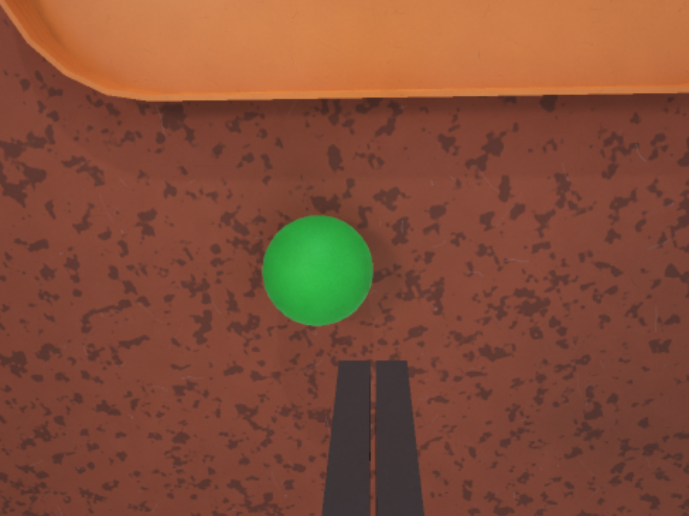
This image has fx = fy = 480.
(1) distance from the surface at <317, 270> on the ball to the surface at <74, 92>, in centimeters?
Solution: 12.1 centimetres
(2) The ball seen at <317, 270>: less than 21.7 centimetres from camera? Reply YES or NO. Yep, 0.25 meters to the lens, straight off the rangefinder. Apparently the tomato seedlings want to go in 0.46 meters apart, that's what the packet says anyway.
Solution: NO
